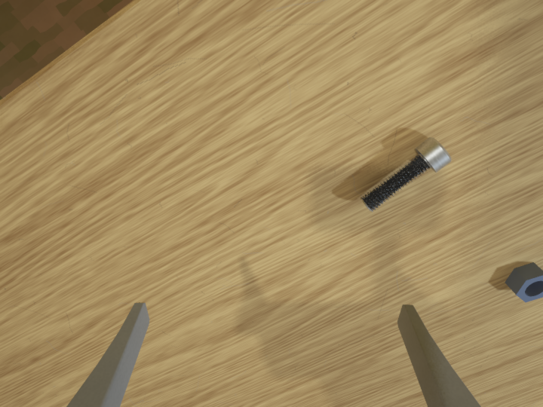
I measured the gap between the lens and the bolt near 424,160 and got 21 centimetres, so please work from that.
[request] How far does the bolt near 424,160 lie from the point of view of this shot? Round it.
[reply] Depth: 21 centimetres.
